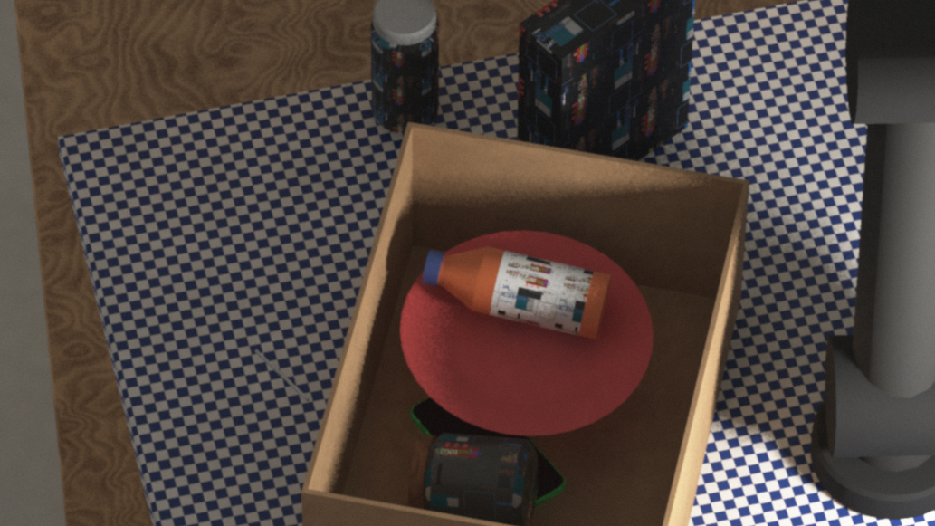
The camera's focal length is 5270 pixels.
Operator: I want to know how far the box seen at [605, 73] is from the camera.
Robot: about 15.1 ft
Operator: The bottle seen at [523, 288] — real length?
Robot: about 0.5 ft
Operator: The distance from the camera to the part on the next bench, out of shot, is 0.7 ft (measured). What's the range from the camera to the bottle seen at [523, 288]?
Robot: about 14.7 ft
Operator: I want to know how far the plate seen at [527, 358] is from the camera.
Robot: about 14.8 ft
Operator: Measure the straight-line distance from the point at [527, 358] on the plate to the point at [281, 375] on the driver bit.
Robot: about 0.7 ft
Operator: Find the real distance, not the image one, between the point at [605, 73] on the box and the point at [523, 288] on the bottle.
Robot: about 0.7 ft
